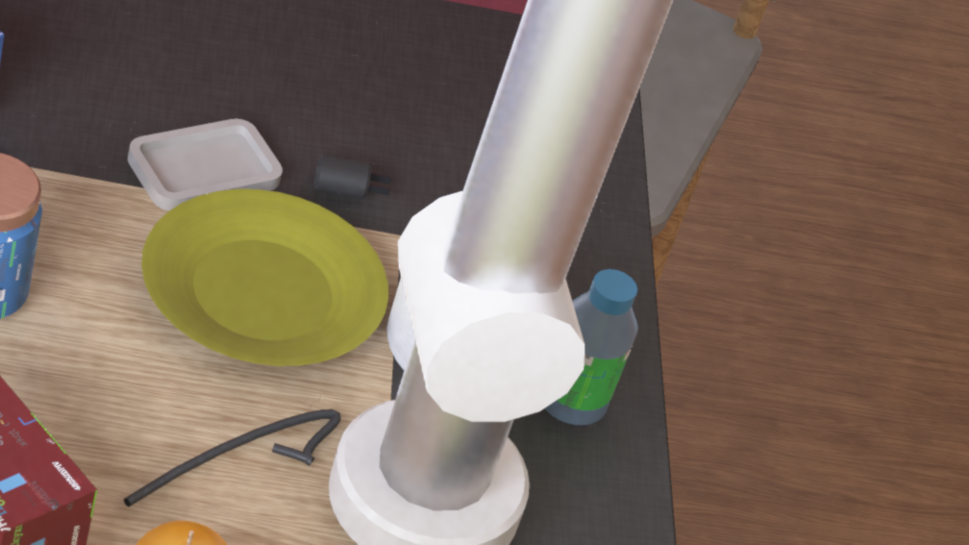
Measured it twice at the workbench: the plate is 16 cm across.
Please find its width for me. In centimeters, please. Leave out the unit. 16
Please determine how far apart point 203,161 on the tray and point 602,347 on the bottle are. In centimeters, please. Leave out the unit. 32
